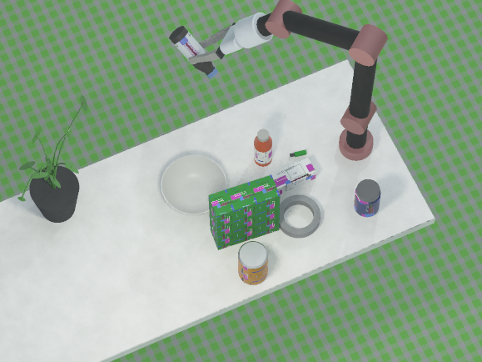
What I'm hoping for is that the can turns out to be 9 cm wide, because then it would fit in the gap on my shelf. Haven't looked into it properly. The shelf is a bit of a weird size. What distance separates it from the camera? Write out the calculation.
Actual span ≈ 7.1 cm
Edges: (238, 263), (267, 263)
Span in the image = 267 − 238 = 29 px
Focal length ≈ 2160 px
Distance = focal length × actual span ÷ span in the image = 2160 × 7.1 ÷ 29 = 528.8 cm
